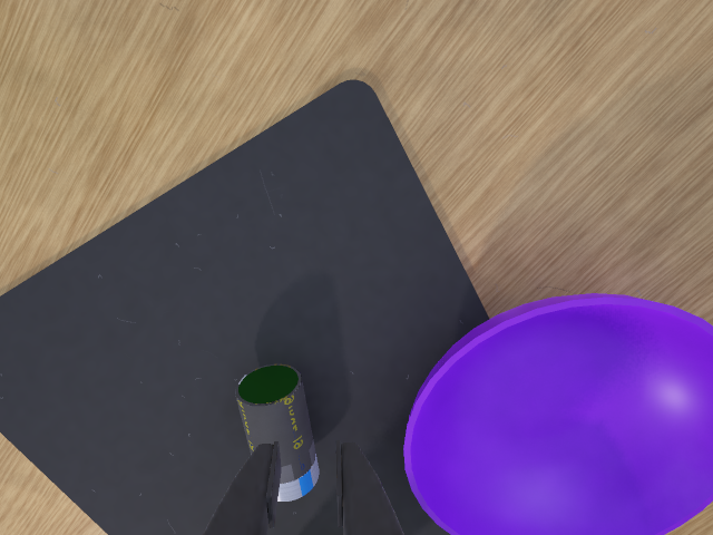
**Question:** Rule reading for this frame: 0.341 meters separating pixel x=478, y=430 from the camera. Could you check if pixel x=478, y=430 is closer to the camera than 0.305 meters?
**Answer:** No.

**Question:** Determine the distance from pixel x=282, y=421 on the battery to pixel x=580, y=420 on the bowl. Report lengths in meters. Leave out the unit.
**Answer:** 0.219

